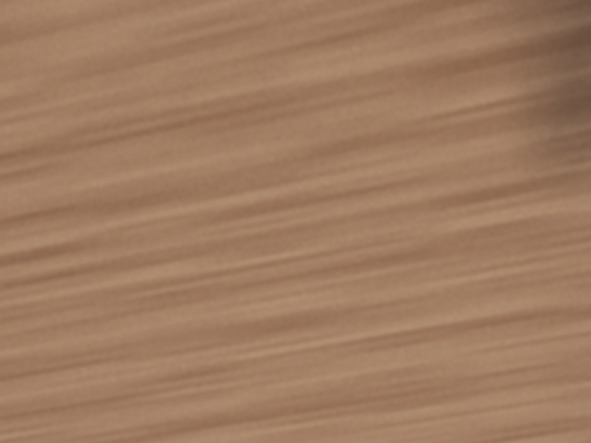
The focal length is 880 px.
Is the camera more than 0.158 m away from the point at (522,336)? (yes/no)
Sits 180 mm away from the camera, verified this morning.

yes

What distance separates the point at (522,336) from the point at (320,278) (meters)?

The vector from the point at (522,336) to the point at (320,278) has a length of 0.043 m.

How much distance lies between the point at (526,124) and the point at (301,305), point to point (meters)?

Measured in 3D, the distance from the point at (526,124) to the point at (301,305) is 0.054 m.

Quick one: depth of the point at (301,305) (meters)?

The point at (301,305) is at a depth of 0.175 m.

